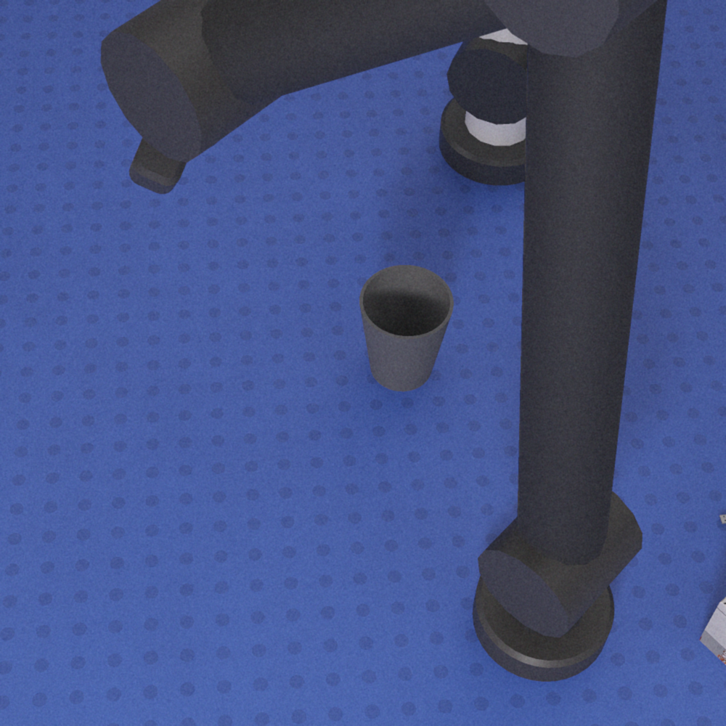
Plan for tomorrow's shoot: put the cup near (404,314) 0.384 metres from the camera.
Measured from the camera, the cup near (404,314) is 1.19 metres away.
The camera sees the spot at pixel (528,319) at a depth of 0.766 metres.
